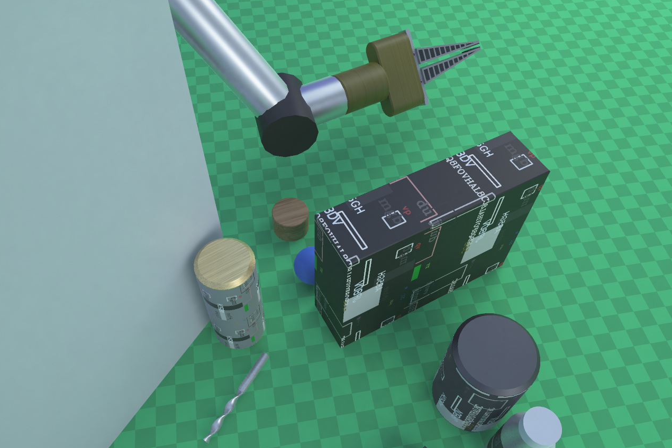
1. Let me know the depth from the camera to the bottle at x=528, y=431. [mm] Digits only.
449
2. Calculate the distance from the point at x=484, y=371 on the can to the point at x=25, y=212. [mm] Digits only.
355
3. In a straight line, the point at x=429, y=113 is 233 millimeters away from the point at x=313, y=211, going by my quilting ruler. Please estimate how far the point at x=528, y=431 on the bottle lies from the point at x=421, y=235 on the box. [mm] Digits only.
174
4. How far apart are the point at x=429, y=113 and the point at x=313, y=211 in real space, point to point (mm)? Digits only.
233
